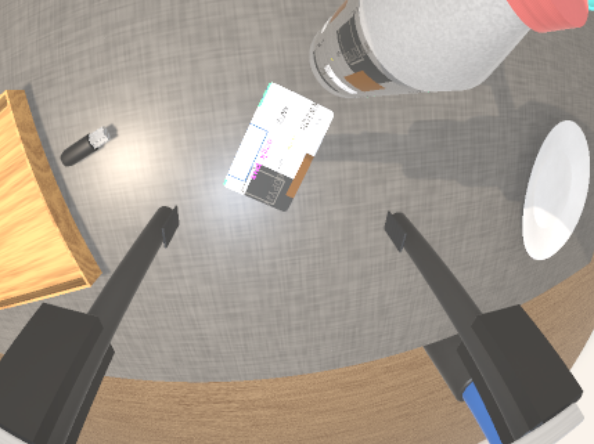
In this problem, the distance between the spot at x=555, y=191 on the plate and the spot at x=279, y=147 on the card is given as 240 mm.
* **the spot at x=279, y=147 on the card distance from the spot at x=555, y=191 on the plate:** 240 mm
